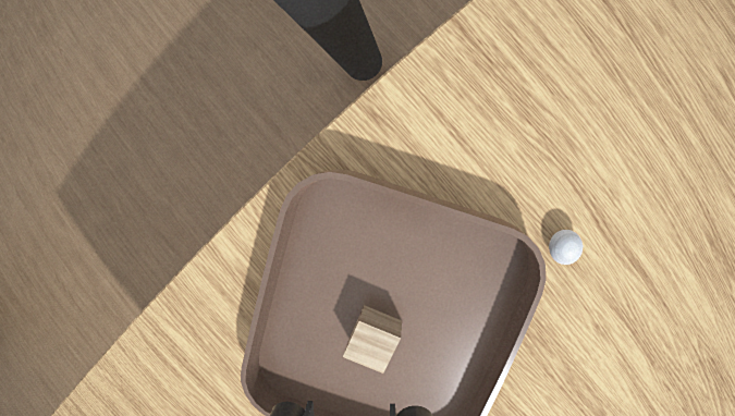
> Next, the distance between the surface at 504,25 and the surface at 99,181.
1169 millimeters
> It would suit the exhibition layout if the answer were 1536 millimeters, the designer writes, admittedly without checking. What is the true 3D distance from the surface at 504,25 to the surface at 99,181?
Approximately 1169 millimeters.
